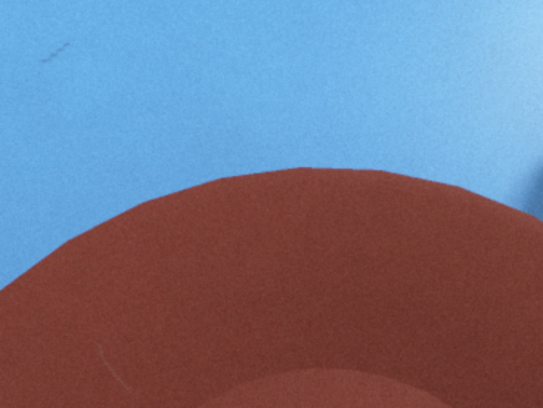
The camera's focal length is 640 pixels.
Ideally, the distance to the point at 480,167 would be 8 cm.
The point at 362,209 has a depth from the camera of 11 cm.
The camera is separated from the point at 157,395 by 11 cm.
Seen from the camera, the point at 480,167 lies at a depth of 13 cm.
